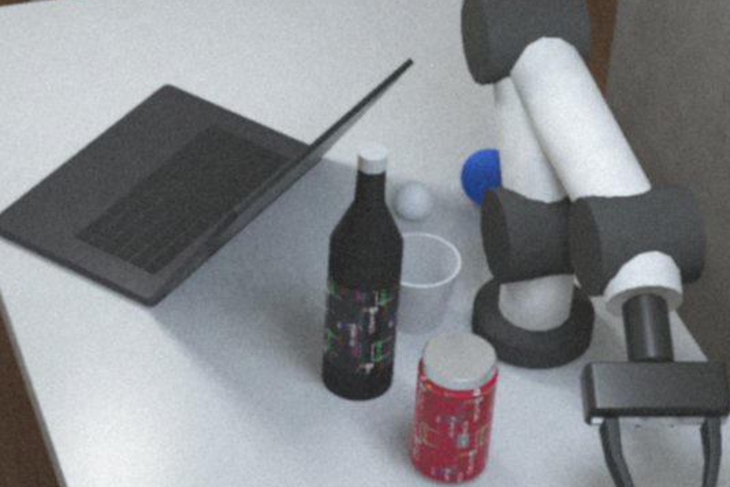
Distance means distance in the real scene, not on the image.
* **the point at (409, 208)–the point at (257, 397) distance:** 0.3 metres.
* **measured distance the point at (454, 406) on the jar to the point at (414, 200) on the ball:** 0.4 metres.
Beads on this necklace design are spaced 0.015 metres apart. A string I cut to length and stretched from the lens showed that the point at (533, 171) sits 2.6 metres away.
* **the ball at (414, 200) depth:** 2.8 metres.
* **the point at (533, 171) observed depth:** 2.6 metres.
